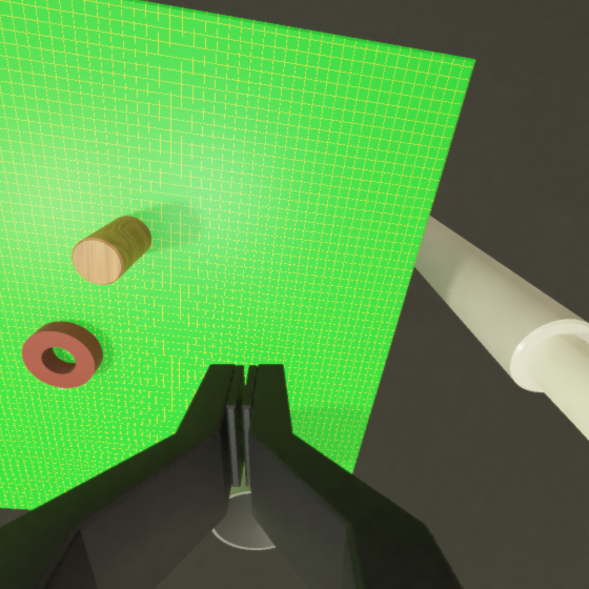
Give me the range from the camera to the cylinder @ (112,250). 264 mm.
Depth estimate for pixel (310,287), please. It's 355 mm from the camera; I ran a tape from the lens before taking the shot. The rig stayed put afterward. 355 mm.
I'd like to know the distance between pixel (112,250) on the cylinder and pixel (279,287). 149 mm.
